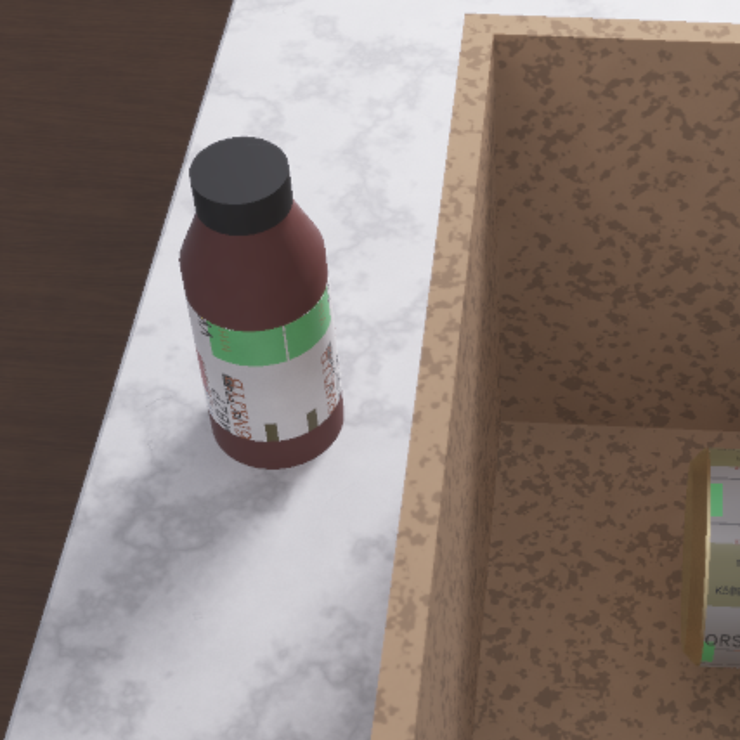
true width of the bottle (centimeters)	4.5
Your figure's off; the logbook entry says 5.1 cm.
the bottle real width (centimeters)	5.1
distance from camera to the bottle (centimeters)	67.2
